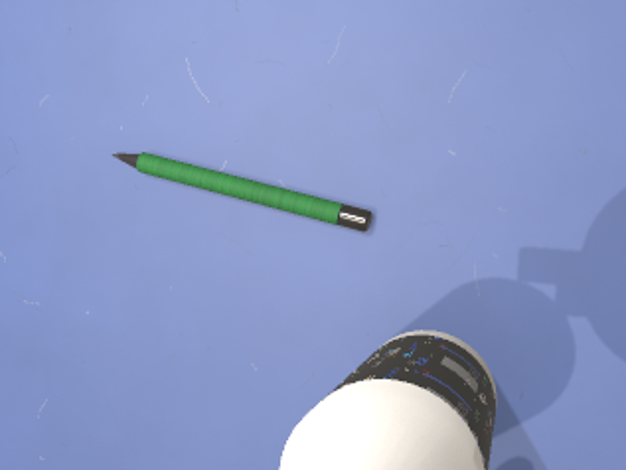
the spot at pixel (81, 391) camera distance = 40.6 centimetres.
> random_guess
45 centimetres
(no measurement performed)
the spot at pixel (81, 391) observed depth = 40.6 centimetres.
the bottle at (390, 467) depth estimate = 20 centimetres.
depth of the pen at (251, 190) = 36.3 centimetres.
